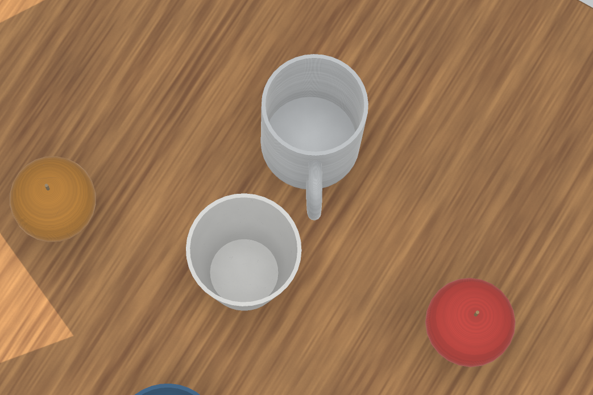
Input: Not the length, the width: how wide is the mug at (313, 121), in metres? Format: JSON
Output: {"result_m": 0.08}
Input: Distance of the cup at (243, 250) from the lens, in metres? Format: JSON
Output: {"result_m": 1.25}
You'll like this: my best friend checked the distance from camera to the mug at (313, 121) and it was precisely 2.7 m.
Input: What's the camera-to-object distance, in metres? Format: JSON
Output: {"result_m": 2.7}
